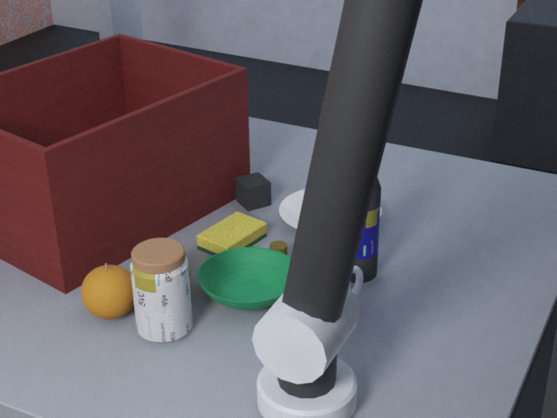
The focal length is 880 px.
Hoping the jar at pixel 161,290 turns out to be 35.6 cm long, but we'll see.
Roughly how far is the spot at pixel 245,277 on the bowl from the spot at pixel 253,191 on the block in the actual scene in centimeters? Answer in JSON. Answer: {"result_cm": 21.1}
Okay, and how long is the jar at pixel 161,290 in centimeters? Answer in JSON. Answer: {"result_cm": 13.5}
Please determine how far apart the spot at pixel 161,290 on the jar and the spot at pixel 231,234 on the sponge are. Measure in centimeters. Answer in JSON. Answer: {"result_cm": 25.8}
